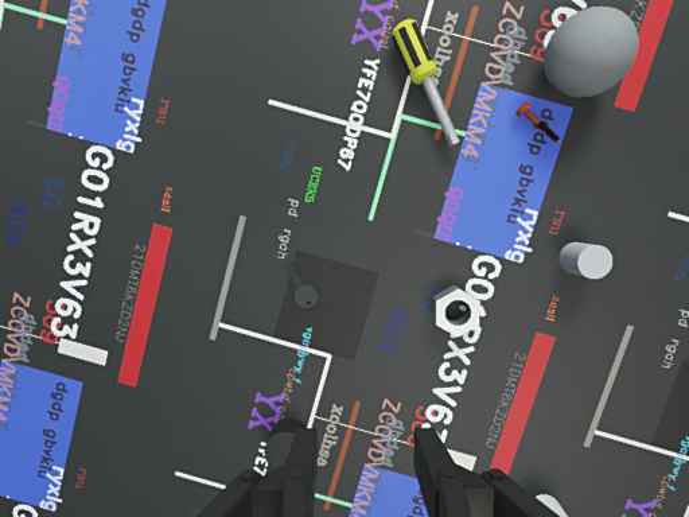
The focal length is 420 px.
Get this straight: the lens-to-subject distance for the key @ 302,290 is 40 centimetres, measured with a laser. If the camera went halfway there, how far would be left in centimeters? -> 20 centimetres
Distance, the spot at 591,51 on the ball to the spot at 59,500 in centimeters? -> 63.8 centimetres
